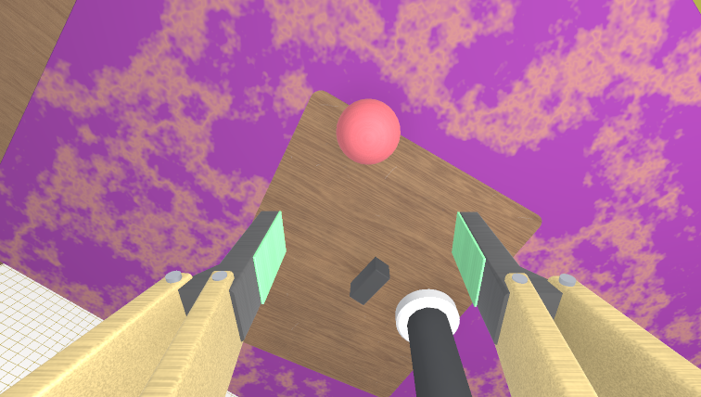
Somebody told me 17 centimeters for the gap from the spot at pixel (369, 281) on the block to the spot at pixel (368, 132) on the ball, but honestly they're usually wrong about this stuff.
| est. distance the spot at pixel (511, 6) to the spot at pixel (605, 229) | 30 centimeters |
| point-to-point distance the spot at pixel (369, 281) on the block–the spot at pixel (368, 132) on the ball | 20 centimeters |
